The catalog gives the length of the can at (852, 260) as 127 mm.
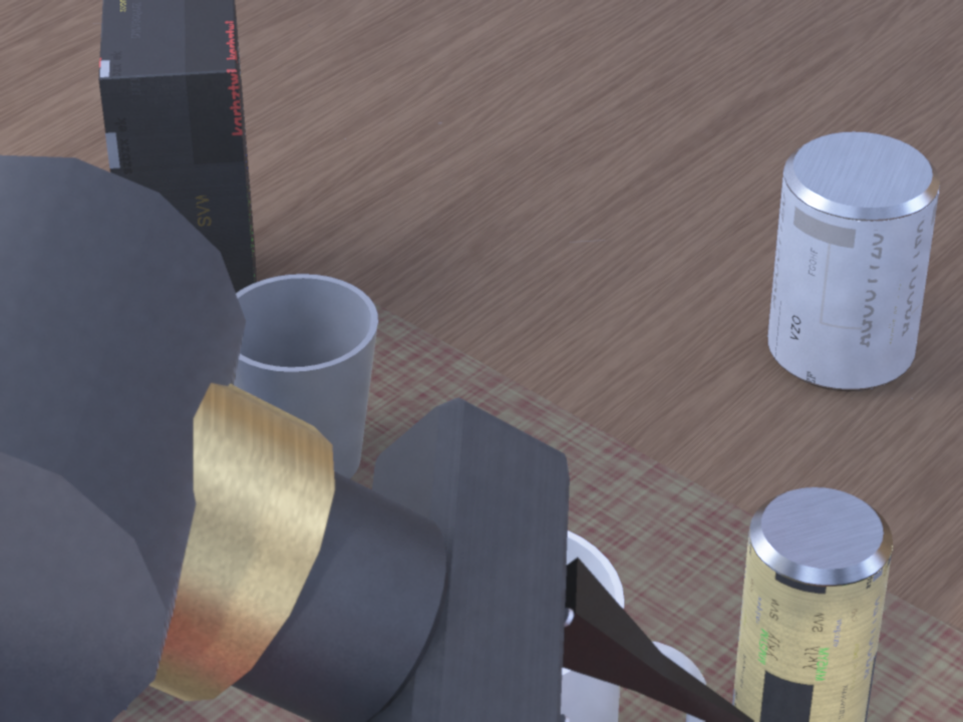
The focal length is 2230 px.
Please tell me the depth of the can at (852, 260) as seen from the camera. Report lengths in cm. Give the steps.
Real size: about 12.7 cm (given)
Edges: (831, 389), (868, 133)
Size in pixels = sqrt((868 - 831)^2 + (389 - 133)^2) = 259 px
Depth = focal length * real size / size in pixels = 2230 * 12.7 / 259 = 109.3 cm
